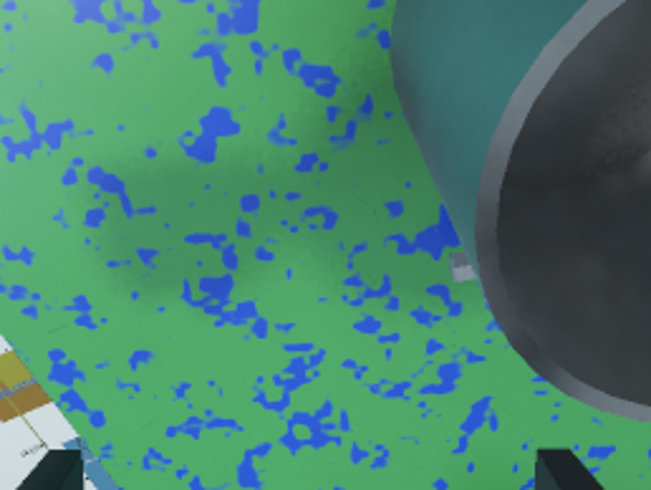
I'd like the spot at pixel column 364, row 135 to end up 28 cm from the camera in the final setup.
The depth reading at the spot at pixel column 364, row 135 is 20 cm.
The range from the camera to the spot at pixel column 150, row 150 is 20 cm.
